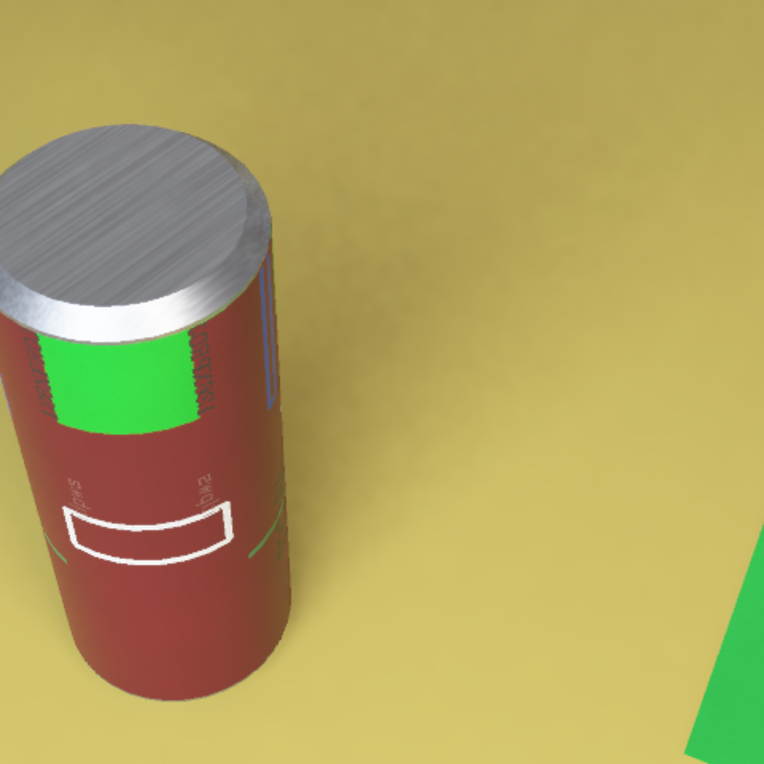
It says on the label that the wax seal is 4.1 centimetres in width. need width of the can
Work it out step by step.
Depth: about 28.9 cm
Edges: (19, 448), (279, 376)
Size in the image = sqrt((279 - 19)^2 + (448 - 376)^2) = 270 px
Focal length: about 1520 px
Real size = depth * size in the image / focal length = 28.9 * 270 / 1520 = 5.1 cm
